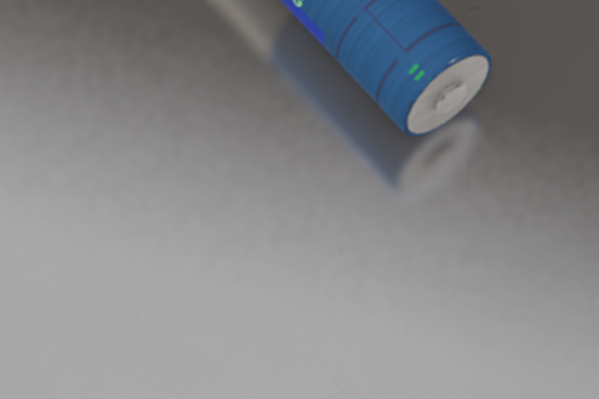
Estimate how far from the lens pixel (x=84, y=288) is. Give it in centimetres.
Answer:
69.8 centimetres.
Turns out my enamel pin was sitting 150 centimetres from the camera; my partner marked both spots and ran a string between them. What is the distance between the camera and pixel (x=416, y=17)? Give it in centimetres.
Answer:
70.8 centimetres.
